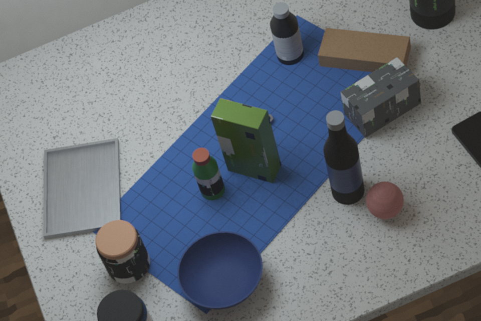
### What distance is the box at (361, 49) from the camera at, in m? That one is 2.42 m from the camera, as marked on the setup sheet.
The stated value is 2.42 metres.

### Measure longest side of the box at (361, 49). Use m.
It's 0.17 metres long.

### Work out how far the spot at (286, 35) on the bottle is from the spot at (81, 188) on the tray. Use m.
It comes to 0.48 metres.

